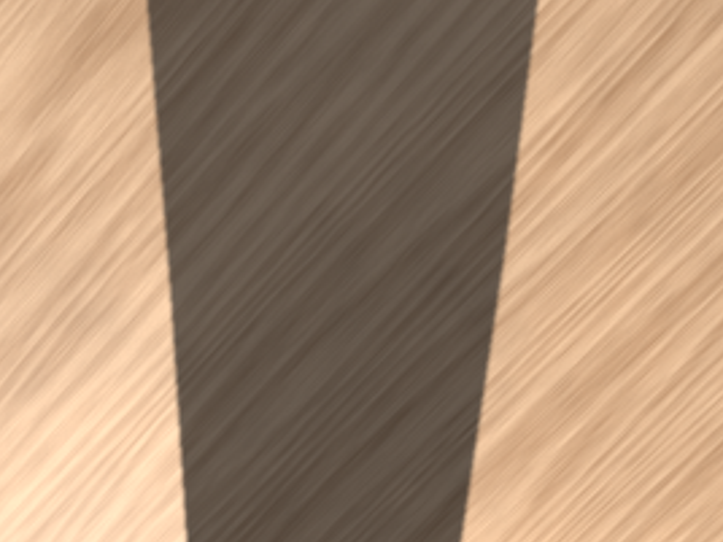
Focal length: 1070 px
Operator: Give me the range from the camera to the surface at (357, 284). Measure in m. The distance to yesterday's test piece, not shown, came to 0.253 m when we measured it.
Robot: Looks like 0.332 m.
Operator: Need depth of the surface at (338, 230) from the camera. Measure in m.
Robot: It's 0.324 m away.
